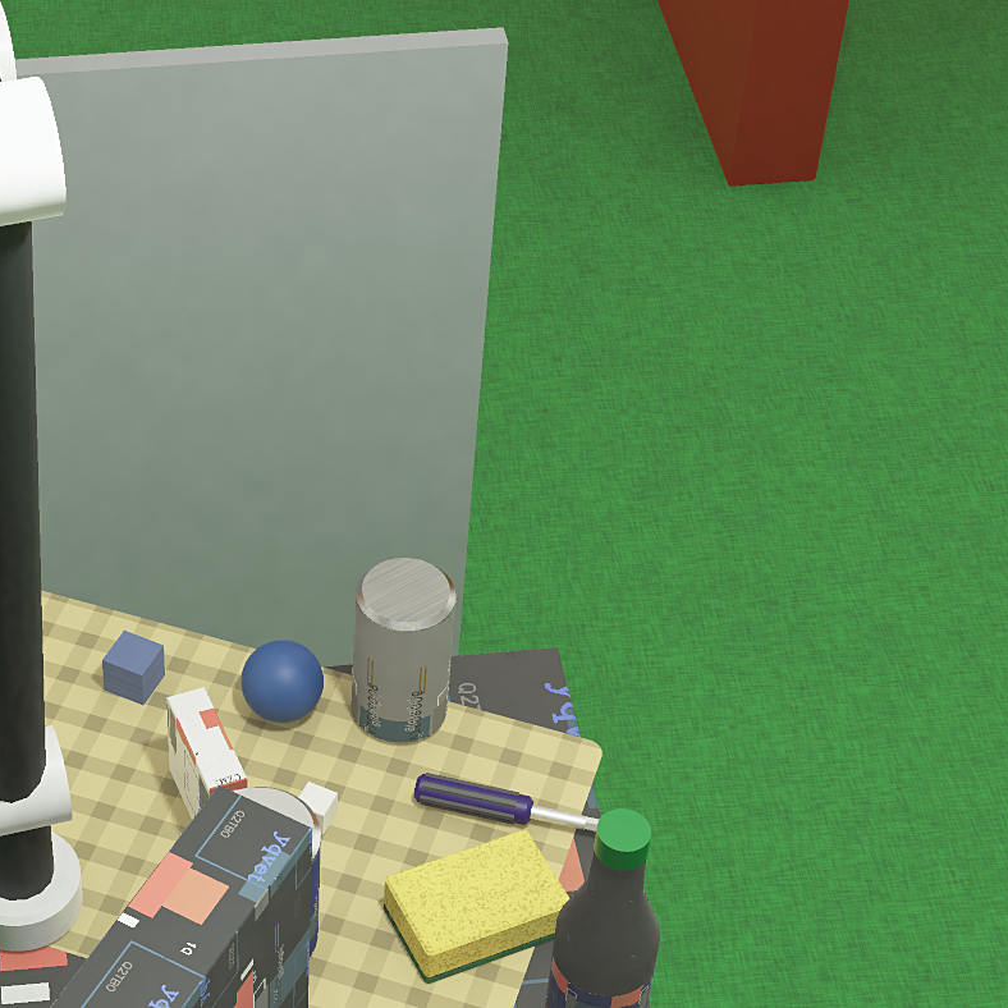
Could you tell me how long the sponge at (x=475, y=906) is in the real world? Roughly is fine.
11 centimeters
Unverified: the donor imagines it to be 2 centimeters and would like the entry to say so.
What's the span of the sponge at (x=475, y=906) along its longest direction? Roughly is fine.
11 centimeters
